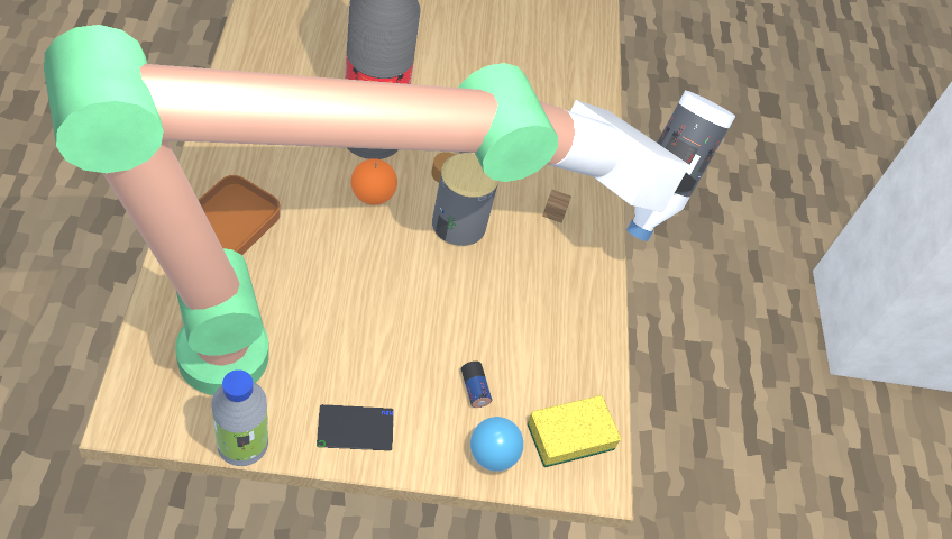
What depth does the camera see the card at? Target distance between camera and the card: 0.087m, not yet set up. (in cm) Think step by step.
Physical size: about 8.6 cm
Edge pixels: (317, 425), (392, 429)
Apparent size = sqrt((392 - 317)^2 + (429 - 425)^2) = 75 px
Focal length: about 980 px
Depth = focal length * physical size / apparent size = 980 * 8.6 / 75 = 112.4 cm
